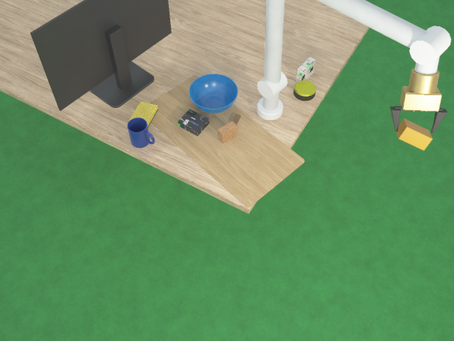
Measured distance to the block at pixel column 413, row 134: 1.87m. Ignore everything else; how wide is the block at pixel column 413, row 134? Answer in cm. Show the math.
Distance from the camera ≈ 187.0 cm, as given
Edge pixels: (410, 144), (418, 126)
Size in the image = sqrt((418 - 410)^2 + (144 - 126)^2) = 20 px
Focal length ≈ 530 px
Actual size = distance from the camera * size in the image / focal length = 187.0 * 20 / 530 = 7.1 cm
